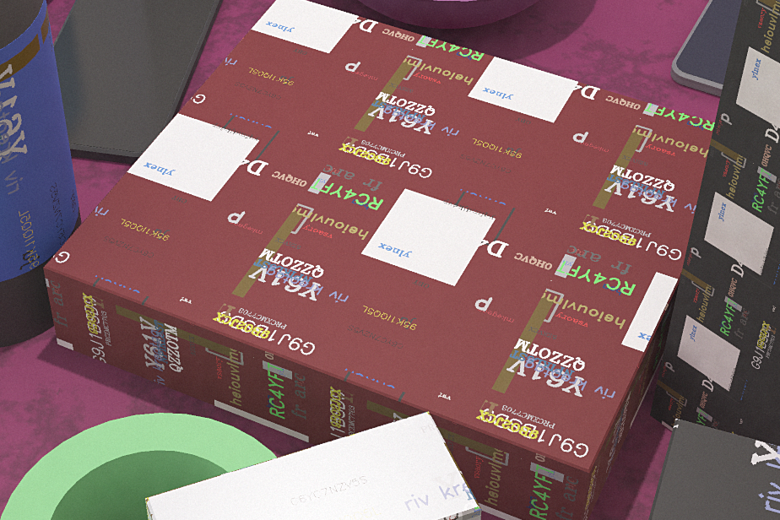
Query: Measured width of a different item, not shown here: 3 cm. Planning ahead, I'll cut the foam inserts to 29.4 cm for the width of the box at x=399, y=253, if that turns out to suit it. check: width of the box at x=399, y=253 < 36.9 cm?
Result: yes
